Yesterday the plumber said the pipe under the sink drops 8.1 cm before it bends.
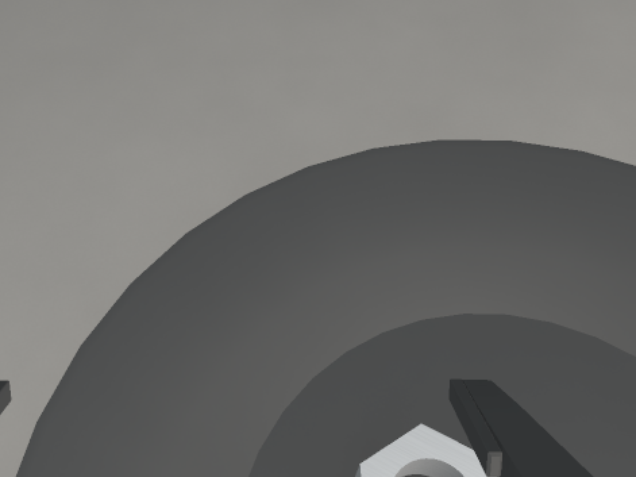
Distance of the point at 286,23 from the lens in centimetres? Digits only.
27.6
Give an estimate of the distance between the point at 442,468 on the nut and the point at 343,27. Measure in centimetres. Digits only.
17.4
